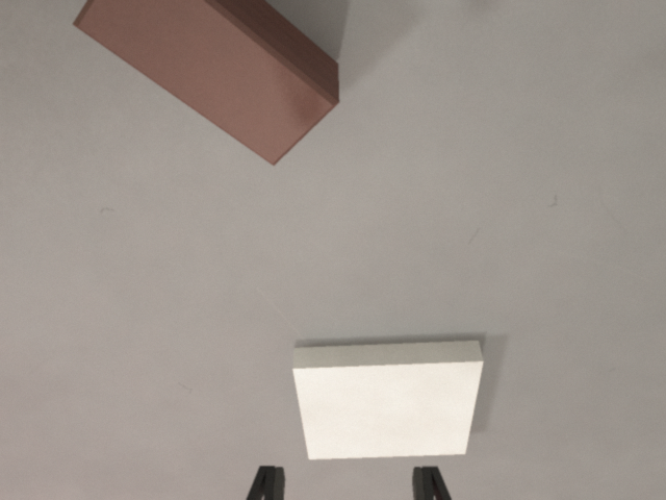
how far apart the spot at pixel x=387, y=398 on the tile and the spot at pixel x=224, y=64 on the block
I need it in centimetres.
That's roughly 15.4 cm.
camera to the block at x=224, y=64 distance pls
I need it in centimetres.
The block at x=224, y=64 sits about 12.7 cm away.
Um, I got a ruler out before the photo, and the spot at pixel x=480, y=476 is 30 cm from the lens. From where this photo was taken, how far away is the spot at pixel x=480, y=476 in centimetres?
Depth: 30 cm.
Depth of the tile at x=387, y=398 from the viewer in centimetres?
23.3 cm.
